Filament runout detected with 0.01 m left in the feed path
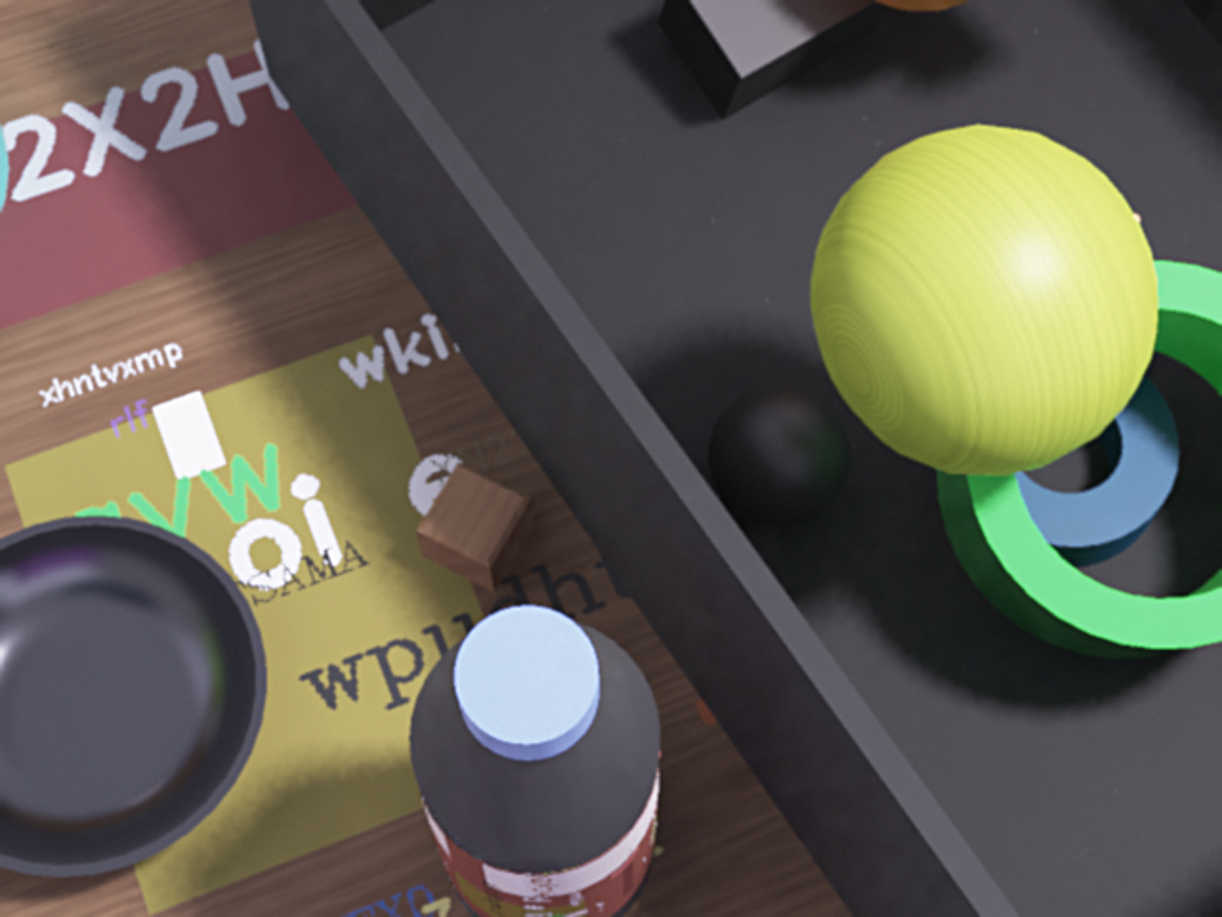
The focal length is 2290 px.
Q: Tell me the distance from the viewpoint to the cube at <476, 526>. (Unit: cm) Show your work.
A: Real size ~ 2.8 cm
Edges: (434, 504), (519, 549)
Size in the image = sqrt((519 - 434)**2 + (549 - 504)**2) = 96 px
Distance = focal length * real size / size in the image = 2290 * 2.8 / 96 = 66.8 cm
